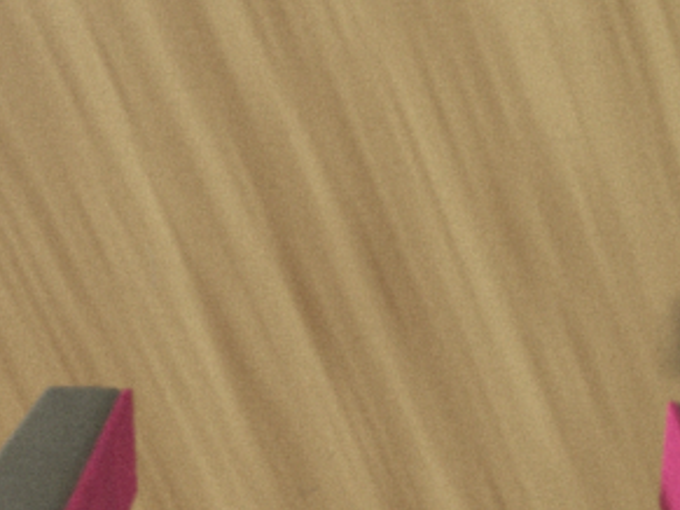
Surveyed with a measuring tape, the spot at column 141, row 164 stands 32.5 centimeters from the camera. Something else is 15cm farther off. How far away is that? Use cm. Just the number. 47.5
